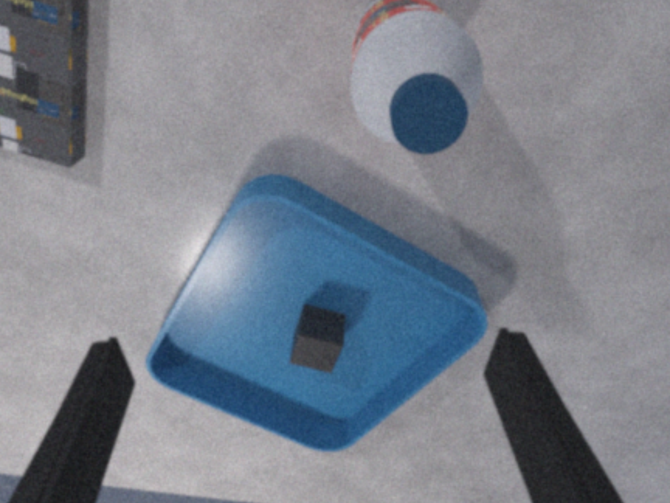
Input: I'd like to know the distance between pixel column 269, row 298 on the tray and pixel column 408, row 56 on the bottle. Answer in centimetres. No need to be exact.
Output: ~31 centimeters
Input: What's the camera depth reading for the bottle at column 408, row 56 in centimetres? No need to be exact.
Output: ~19 centimeters
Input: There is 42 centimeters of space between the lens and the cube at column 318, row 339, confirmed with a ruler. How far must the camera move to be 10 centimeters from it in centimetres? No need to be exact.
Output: 32 centimeters
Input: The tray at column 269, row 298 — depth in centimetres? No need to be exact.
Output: ~45 centimeters
